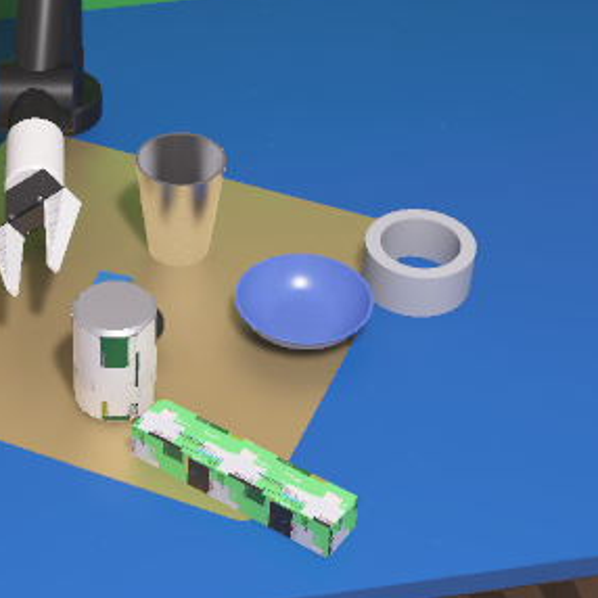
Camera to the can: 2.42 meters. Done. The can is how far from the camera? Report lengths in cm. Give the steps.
Distance from the camera ≈ 242.0 cm (from the question)
Answer: 242.0 cm
